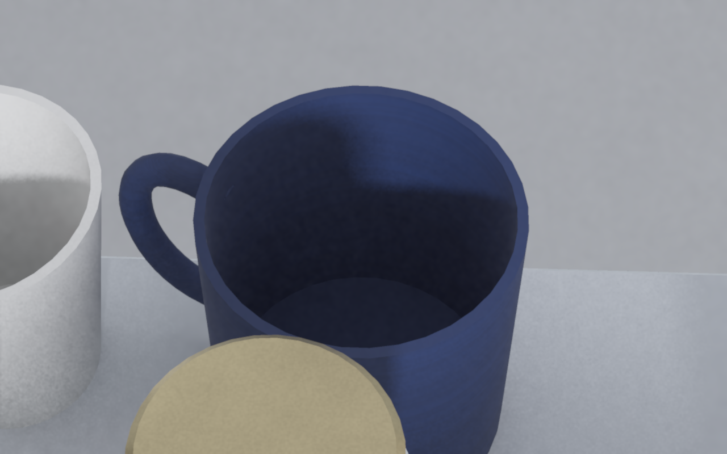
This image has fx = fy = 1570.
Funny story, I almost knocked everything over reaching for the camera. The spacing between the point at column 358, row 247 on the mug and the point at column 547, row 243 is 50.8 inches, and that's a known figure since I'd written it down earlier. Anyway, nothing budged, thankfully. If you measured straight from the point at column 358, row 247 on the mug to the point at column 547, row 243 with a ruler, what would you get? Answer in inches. 50.8 inches
